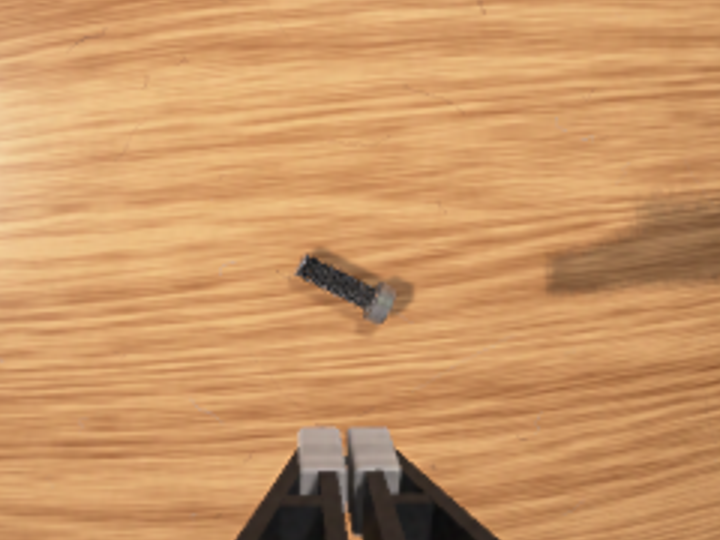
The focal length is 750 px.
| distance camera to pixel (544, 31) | 22 cm |
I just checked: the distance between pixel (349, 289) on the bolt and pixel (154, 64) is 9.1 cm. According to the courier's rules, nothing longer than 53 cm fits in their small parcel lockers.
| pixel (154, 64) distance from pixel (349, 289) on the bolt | 9.1 cm |
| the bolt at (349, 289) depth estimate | 22.9 cm |
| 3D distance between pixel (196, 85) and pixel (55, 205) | 5.9 cm |
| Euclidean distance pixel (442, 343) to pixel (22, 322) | 13.9 cm |
